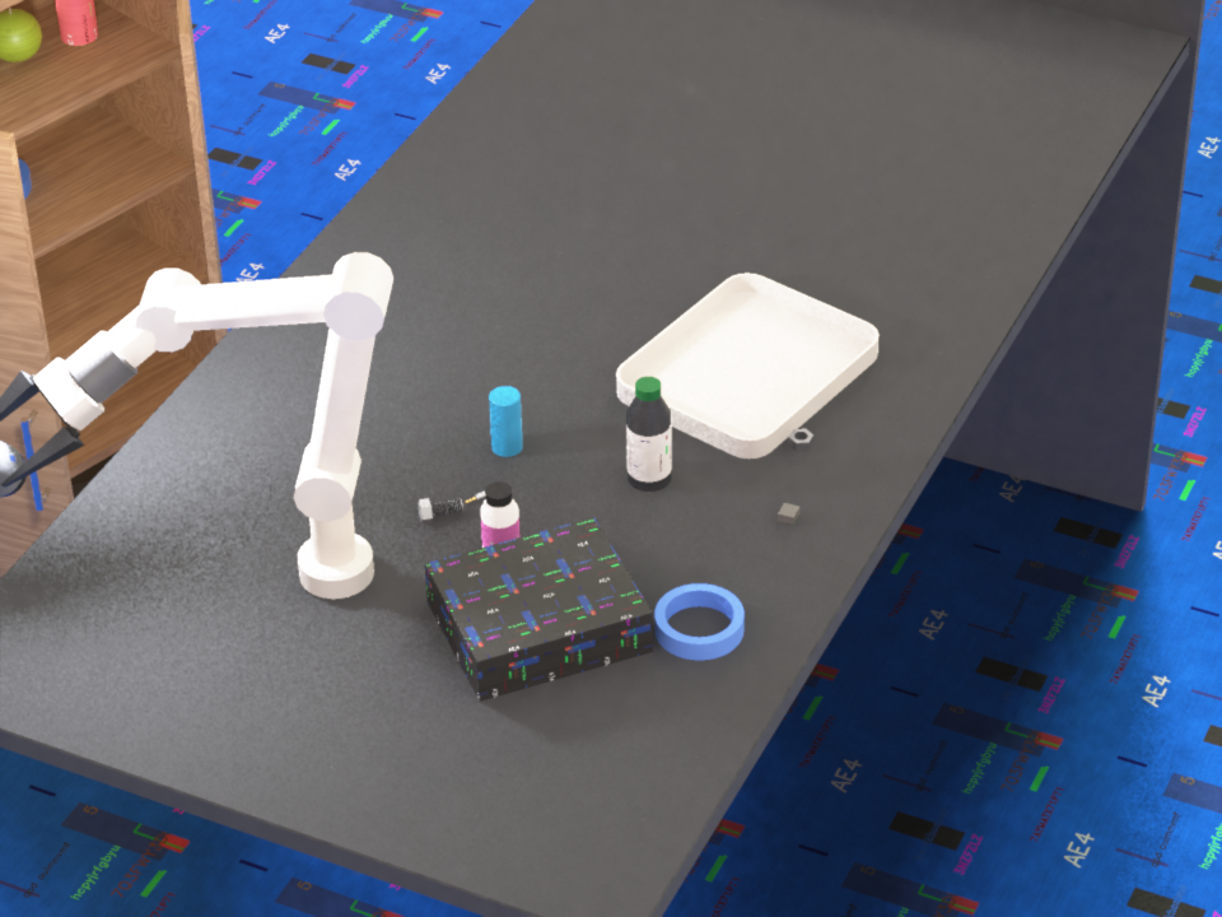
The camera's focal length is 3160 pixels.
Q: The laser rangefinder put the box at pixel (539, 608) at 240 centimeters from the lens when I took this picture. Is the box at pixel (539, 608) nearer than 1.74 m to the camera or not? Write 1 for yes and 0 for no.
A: 0
